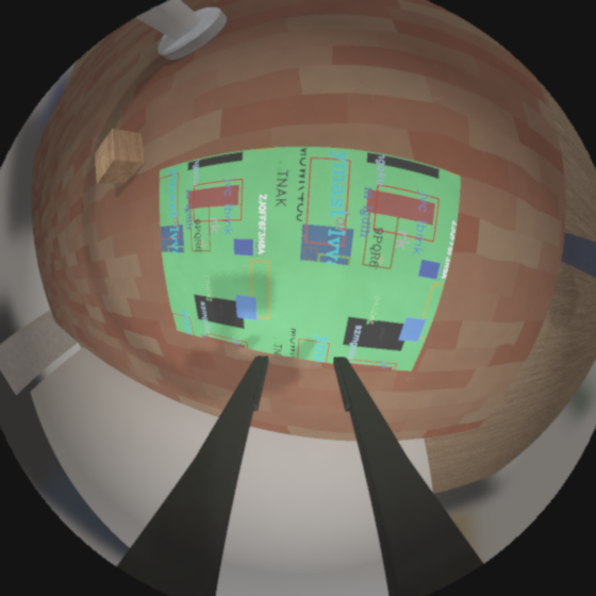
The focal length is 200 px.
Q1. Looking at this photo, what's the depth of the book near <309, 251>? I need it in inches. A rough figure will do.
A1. 5 in

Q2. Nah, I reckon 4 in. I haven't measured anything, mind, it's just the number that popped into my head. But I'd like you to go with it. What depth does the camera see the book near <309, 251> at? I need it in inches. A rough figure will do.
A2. 5 in

